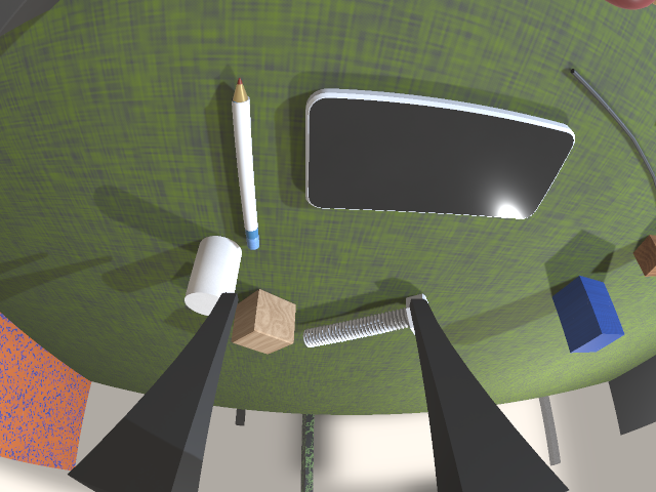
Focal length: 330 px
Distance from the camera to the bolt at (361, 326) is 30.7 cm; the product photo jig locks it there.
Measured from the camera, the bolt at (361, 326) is 30.7 cm away.
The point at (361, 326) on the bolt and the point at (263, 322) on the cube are 9.2 cm apart.
